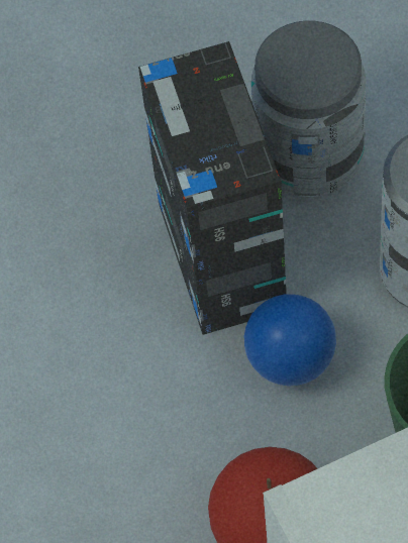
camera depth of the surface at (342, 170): 1.4 m
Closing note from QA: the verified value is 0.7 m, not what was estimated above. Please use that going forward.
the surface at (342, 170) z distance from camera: 0.7 m
